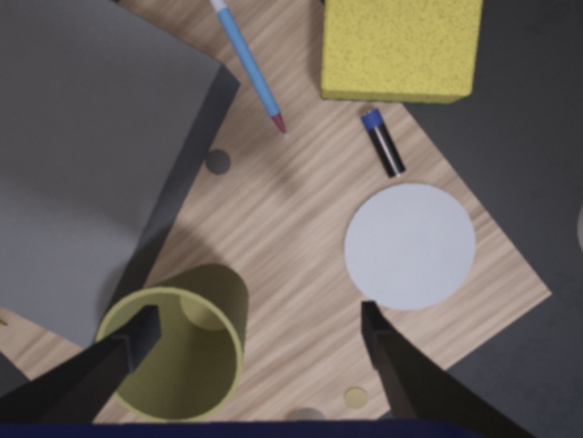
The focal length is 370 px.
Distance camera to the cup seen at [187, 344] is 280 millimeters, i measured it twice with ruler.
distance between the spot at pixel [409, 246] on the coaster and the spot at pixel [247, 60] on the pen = 183 millimeters.
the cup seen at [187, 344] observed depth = 280 millimeters.
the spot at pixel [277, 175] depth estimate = 286 millimeters.
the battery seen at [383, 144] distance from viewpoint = 265 millimeters.
